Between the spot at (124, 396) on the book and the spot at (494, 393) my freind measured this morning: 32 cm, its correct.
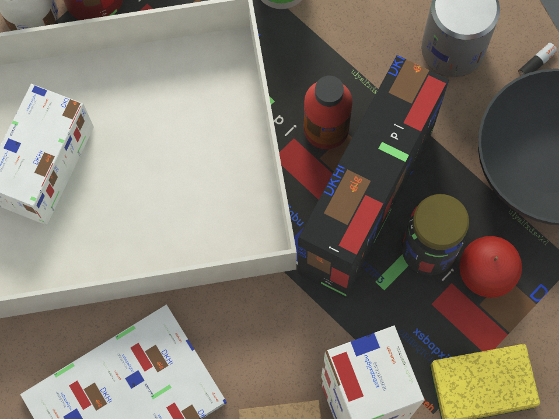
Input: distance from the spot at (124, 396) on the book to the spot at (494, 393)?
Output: No need to estimate: it's 32 cm.
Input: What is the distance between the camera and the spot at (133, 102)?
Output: The camera is 112.9 cm from the spot at (133, 102).
